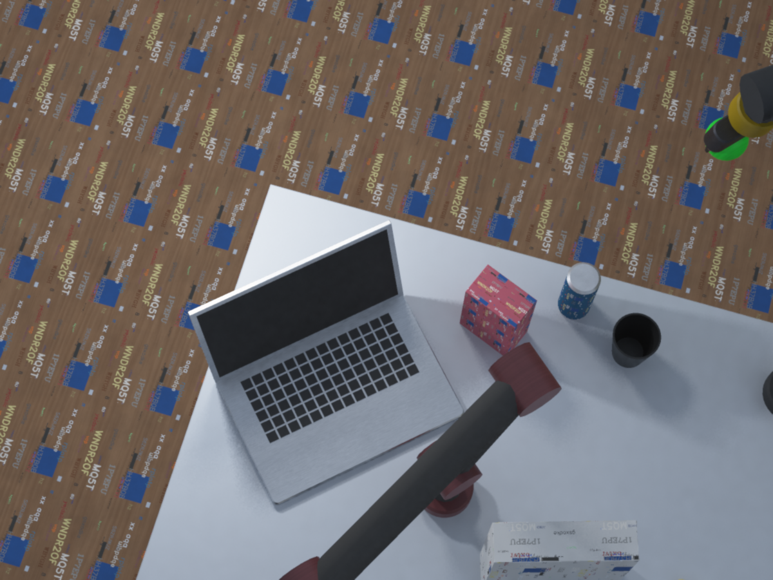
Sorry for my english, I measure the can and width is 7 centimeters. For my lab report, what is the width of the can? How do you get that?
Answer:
Actual size: about 7.0 cm (your figure)
There's nothing to calculate: the width is 7.0 cm.
